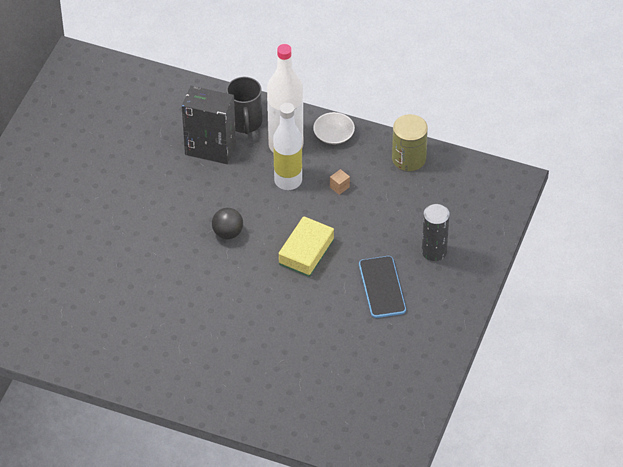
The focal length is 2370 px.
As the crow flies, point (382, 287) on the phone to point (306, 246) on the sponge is 0.18 m.
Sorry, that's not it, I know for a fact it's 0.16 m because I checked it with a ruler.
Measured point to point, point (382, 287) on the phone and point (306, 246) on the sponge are 0.16 m apart.
